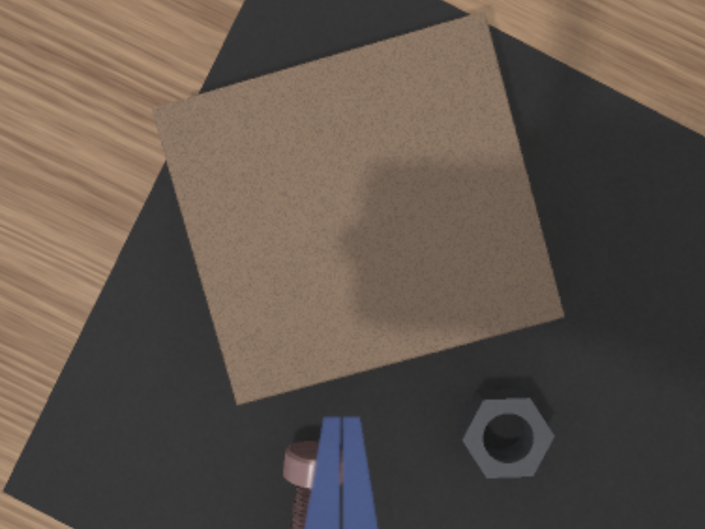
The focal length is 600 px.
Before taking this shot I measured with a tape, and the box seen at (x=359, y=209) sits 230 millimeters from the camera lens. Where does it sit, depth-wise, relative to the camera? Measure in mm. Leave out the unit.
230

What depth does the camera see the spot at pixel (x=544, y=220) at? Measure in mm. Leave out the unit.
265

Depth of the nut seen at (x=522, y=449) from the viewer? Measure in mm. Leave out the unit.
259

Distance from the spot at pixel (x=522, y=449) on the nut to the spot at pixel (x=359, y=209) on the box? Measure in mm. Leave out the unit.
126

